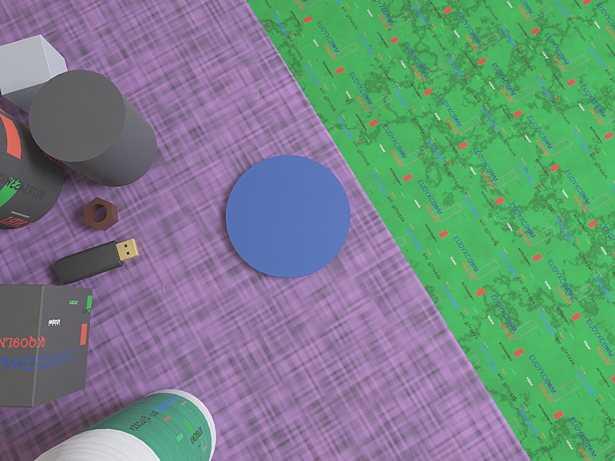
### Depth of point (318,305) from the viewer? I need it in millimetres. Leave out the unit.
342

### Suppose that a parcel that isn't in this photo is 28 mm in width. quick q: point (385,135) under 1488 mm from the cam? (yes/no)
yes

